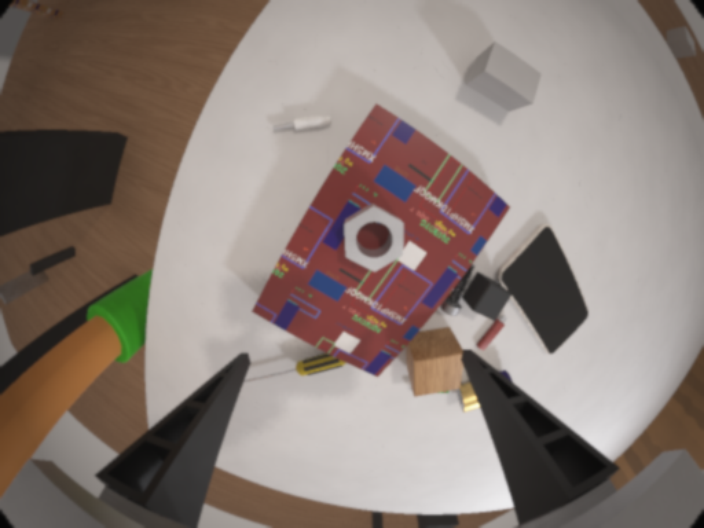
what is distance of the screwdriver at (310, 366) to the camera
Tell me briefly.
In camera coordinates, the screwdriver at (310, 366) has a depth of 9.5 inches.
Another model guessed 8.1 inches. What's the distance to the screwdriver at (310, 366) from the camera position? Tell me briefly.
The screwdriver at (310, 366) sits 9.5 inches from the camera.
